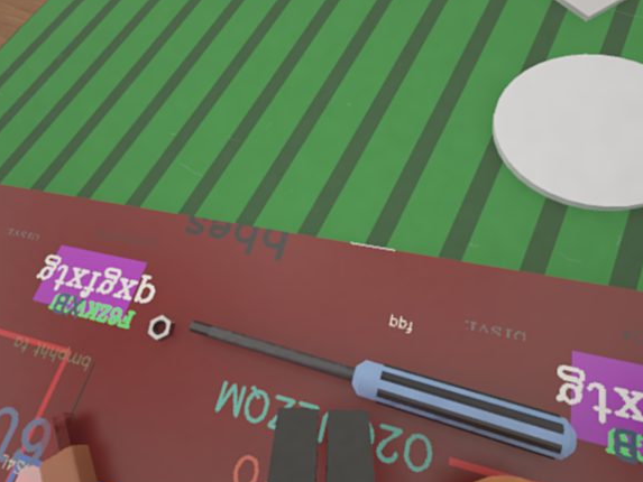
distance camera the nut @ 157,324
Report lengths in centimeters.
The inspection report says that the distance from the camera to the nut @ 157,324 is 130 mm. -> 13 cm.
